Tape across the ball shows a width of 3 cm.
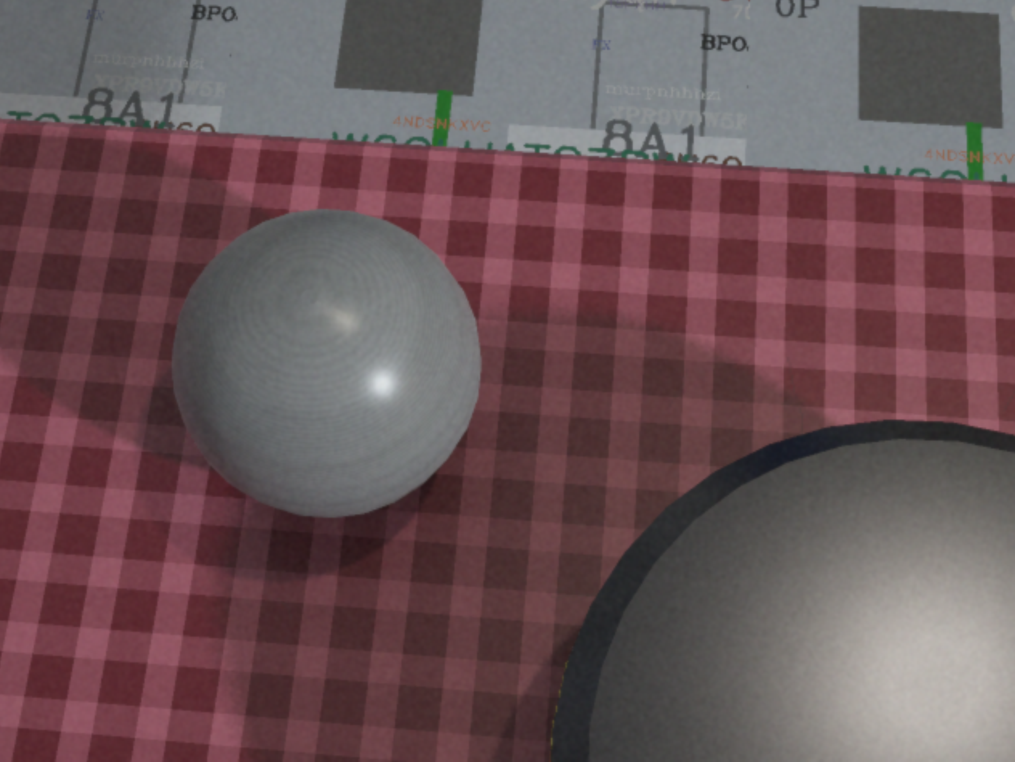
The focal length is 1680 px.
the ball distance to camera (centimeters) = 16
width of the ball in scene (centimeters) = 3
